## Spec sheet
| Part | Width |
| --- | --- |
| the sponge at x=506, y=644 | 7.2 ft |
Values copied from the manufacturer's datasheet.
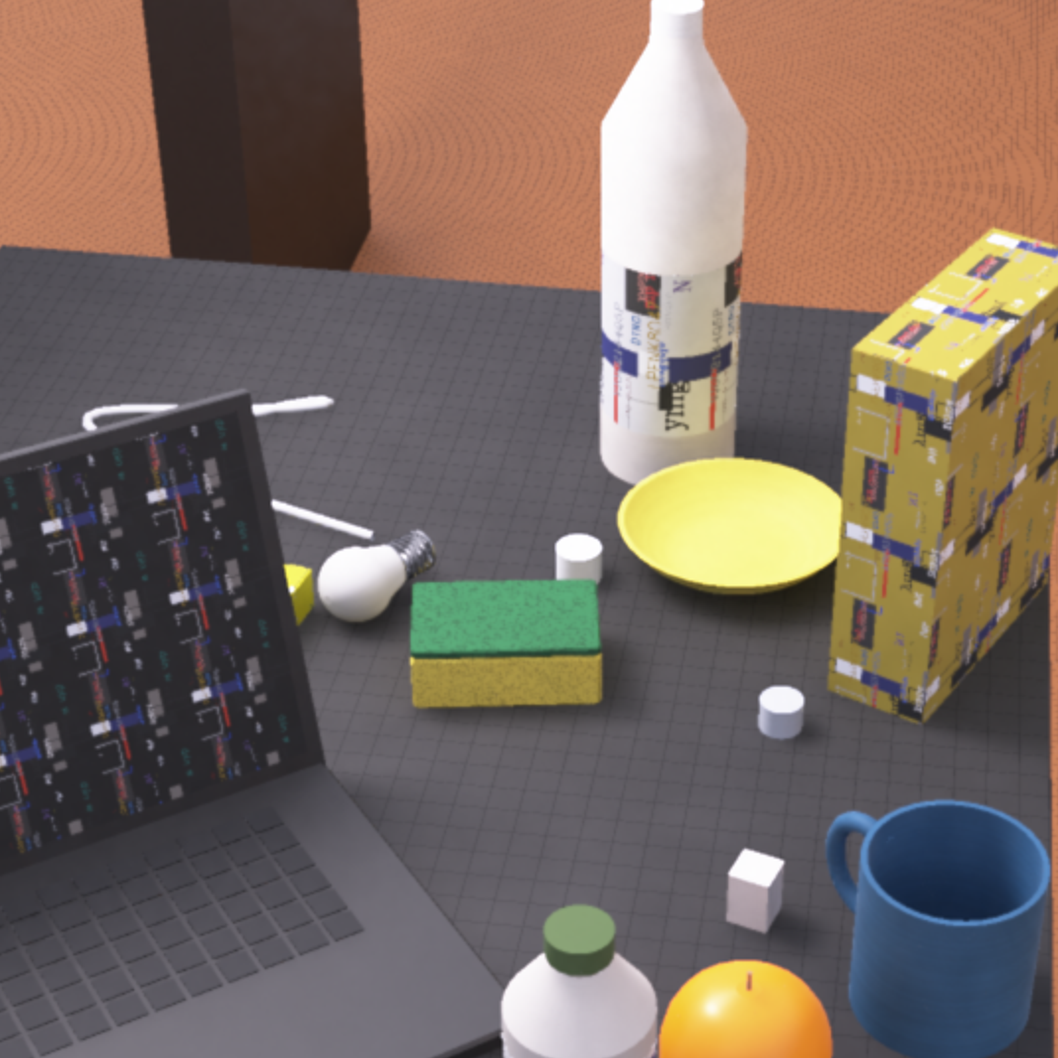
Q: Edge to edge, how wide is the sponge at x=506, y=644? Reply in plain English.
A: 7.2 ft can't be right. It looks like about 0.3 ft.
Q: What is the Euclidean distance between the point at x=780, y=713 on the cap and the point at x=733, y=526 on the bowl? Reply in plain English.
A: The distance is about 0.7 ft.
